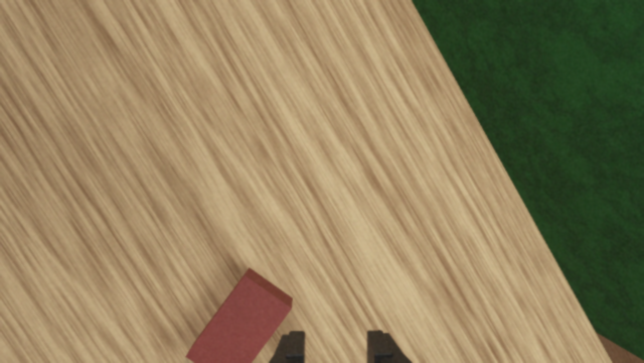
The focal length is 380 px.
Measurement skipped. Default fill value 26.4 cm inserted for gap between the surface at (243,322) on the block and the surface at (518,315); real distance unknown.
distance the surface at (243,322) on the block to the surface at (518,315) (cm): 19.4
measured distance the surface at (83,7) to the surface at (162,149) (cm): 10.4
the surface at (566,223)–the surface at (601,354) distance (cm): 63.9
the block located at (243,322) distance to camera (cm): 24.6
